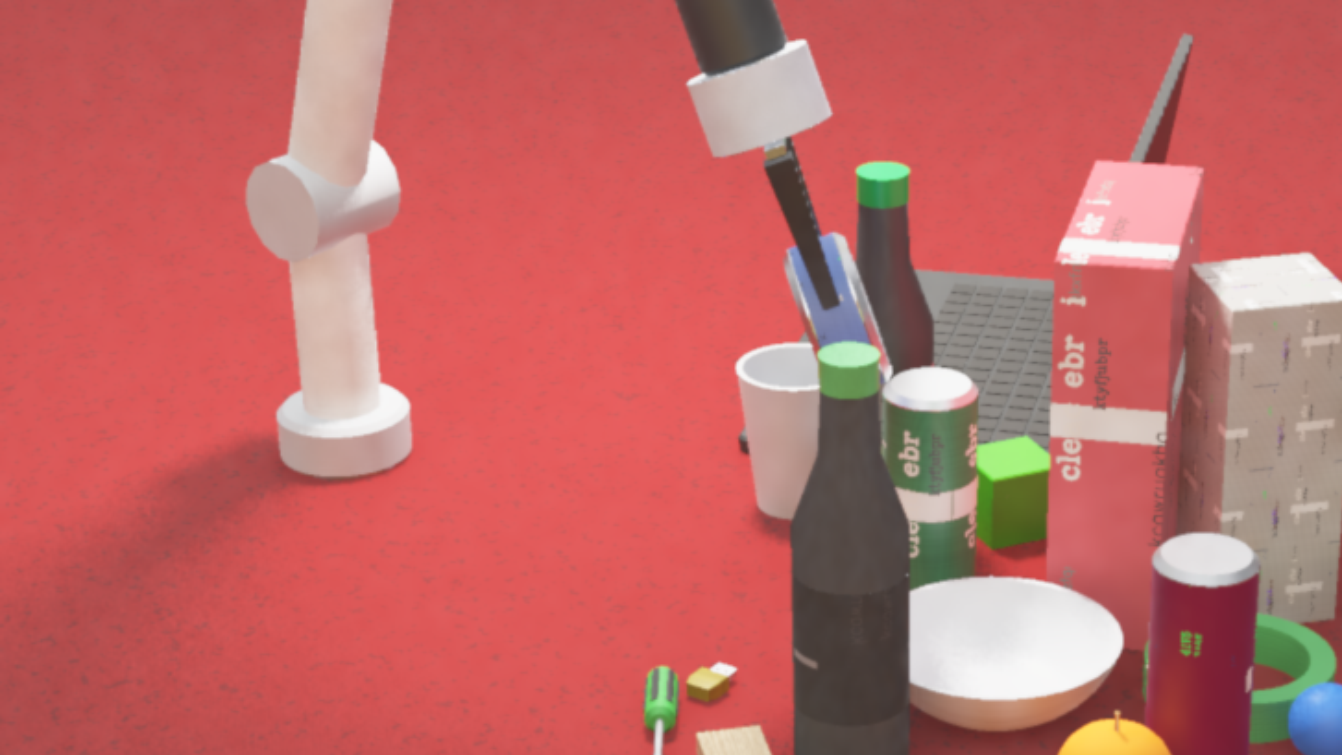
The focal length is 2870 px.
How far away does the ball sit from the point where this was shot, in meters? It's roughly 1.47 metres from the lens.
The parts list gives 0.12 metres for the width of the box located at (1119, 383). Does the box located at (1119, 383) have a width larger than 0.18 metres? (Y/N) N.
